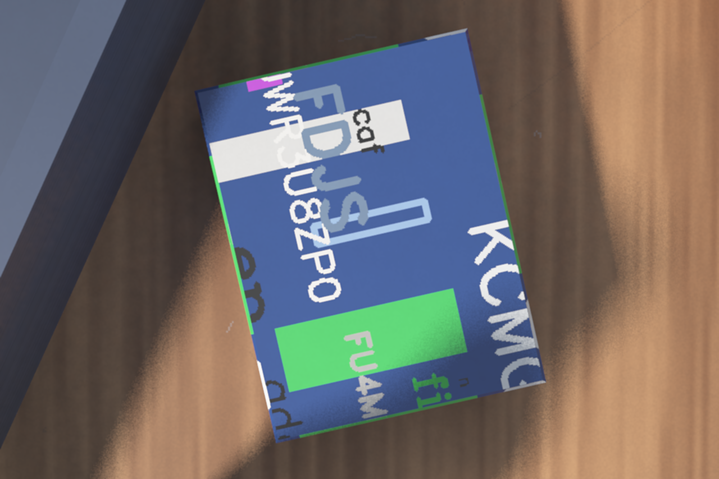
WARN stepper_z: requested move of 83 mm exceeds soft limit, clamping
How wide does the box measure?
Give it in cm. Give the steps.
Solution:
Depth ≈ 28.0 cm
Edge pixels: (235, 266), (506, 205)
Size in pixels = √((506 - 235)² + (266 - 205)²) = 278 px
Focal length ≈ 1150 px
Actual size = depth × size in pixels / focal length = 28.0 × 278 / 1150 = 6.8 cm
